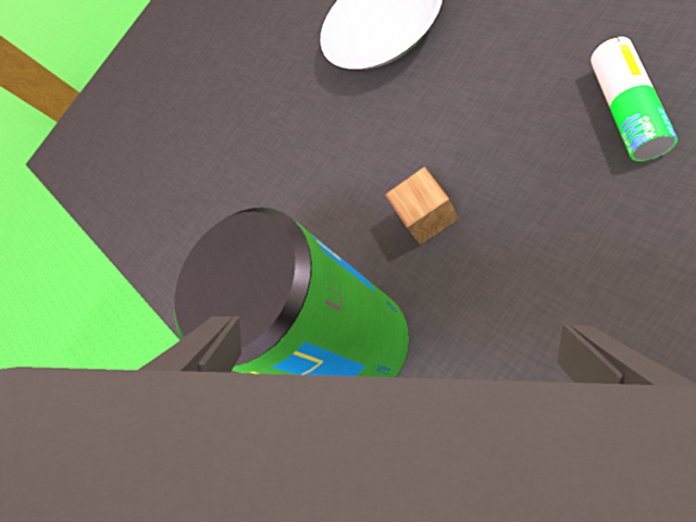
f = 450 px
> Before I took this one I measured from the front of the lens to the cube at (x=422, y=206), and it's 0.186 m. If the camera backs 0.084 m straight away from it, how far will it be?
0.27 m
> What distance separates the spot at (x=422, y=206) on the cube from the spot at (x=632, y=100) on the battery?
0.087 m
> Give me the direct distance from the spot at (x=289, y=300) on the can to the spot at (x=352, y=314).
0.031 m
